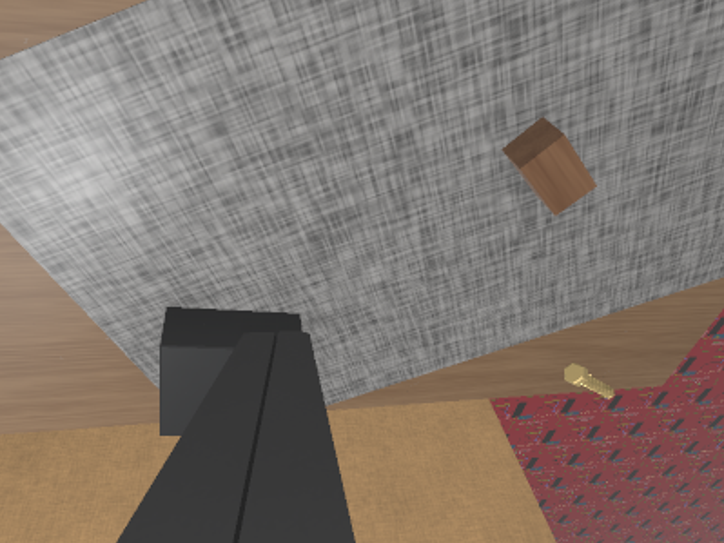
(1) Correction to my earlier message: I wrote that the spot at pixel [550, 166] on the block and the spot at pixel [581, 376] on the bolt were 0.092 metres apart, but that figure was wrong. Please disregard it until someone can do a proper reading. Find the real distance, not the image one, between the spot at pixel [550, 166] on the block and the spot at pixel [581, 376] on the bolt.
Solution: 0.209 metres
